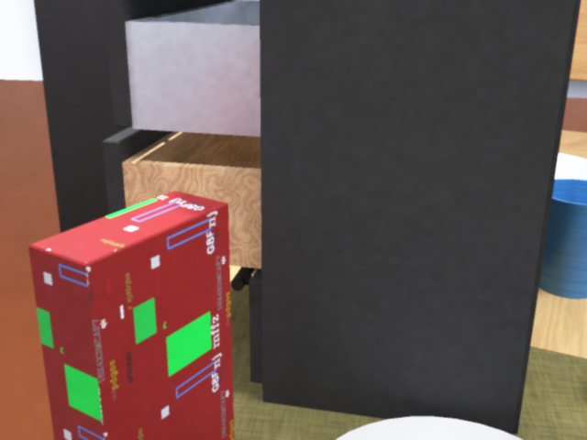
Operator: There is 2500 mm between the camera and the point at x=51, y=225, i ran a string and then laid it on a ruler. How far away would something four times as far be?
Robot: That would be 10000 mm.
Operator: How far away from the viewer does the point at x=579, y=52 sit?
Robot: 1876 mm.
